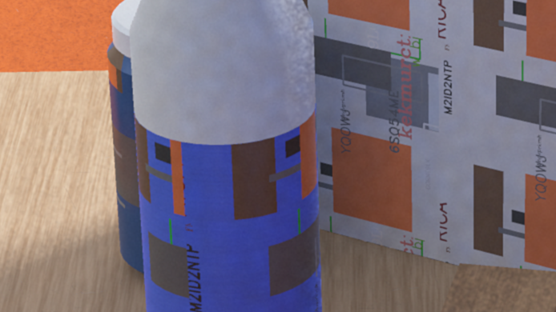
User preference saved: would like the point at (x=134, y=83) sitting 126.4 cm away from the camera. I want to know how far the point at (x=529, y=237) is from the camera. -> It's 124.3 cm away.
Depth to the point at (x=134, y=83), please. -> 107.6 cm.
